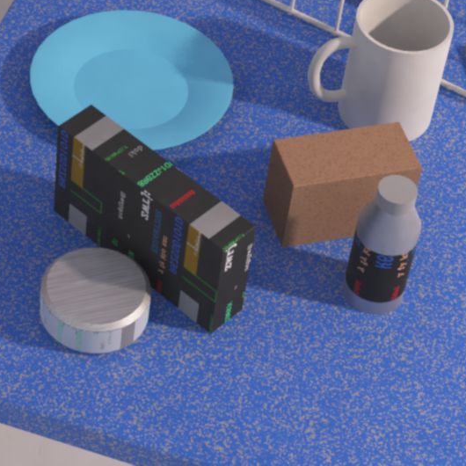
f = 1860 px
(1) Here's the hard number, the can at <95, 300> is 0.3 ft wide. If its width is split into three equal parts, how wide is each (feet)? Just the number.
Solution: 0.1
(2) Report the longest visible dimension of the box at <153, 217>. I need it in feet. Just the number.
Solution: 0.7
